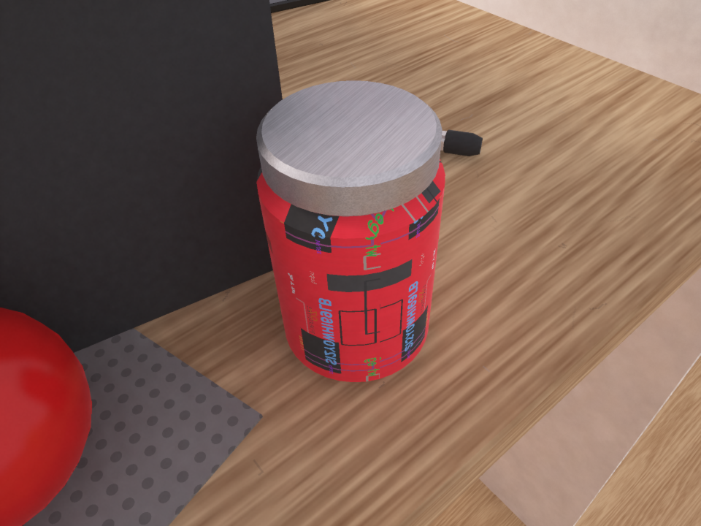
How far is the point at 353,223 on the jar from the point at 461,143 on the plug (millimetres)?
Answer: Roughly 190 millimeters in a straight line.
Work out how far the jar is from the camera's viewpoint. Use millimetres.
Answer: Roughly 171 millimeters from the viewpoint.
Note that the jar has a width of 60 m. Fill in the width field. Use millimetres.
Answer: It looks closer to 60 millimeters, so I'd double-check that 60 m.
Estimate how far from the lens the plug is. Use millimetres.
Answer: About 338 millimeters from the camera.
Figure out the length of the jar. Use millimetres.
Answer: Roughly 117 millimeters at its longest.
